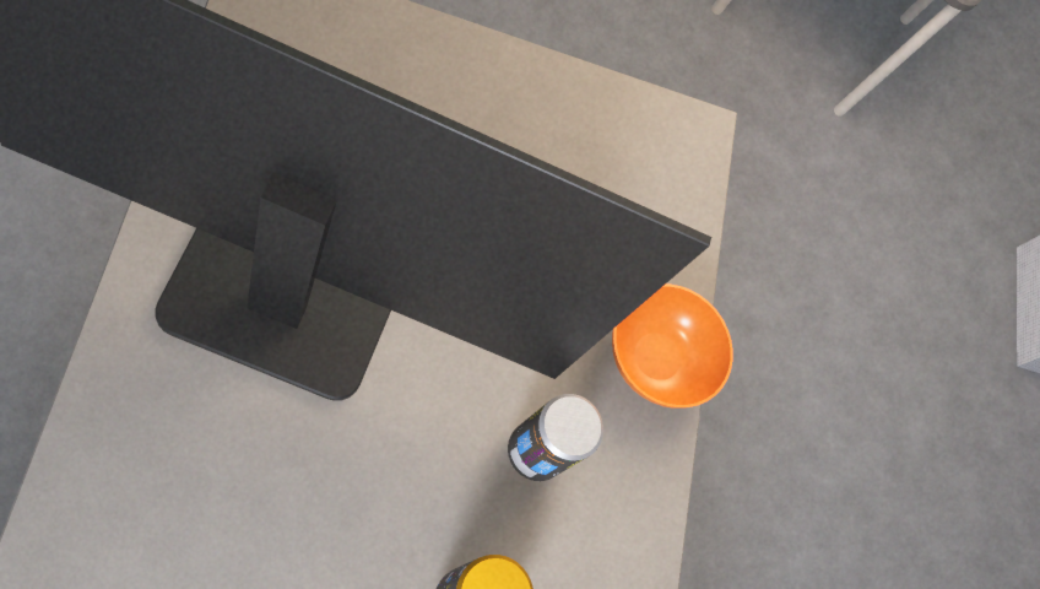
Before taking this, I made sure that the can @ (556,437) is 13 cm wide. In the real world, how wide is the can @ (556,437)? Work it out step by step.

Real span ≈ 13.0 cm (given)
So the width is 13.0 cm.
